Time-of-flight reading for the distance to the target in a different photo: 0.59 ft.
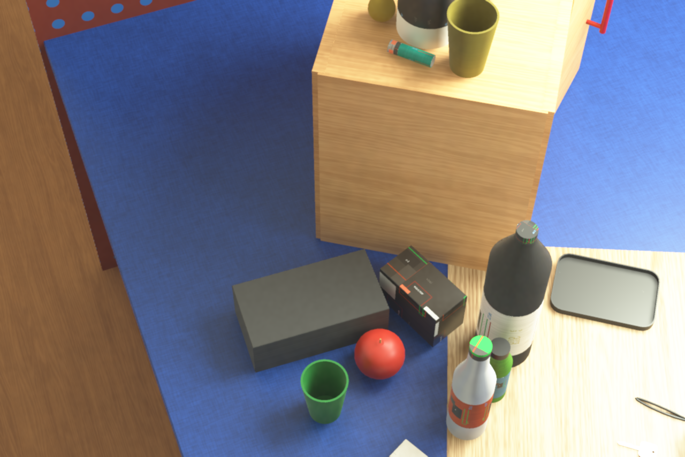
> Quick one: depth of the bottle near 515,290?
5.7 ft from the camera.
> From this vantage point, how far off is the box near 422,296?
The box near 422,296 sits about 6.3 ft away.
